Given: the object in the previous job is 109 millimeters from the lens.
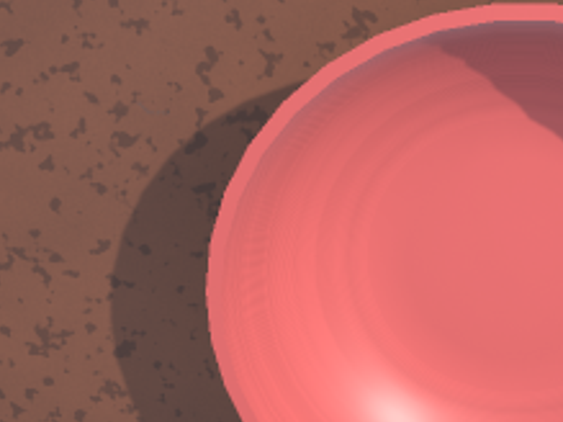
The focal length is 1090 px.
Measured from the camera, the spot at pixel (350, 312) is 247 millimeters away.
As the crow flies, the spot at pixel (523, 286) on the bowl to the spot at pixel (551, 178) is 26 millimeters.
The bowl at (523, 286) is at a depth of 240 millimeters.
